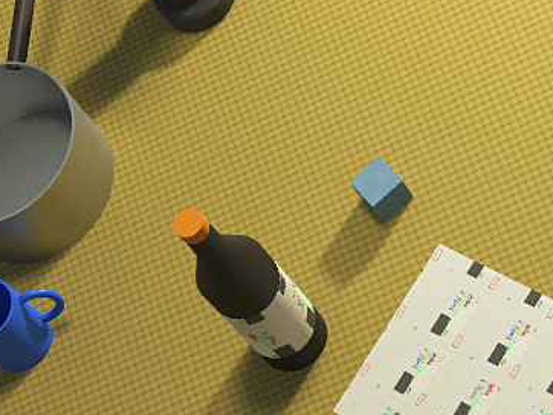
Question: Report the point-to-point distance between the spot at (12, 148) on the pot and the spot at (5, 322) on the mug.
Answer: 0.28 m

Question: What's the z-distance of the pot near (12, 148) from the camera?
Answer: 2.54 m

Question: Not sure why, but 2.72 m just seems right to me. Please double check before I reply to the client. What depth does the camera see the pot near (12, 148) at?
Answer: 2.54 m

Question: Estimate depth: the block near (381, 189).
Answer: 2.3 m

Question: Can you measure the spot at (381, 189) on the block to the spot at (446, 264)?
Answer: 0.1 m

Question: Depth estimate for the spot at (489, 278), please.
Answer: 2.27 m

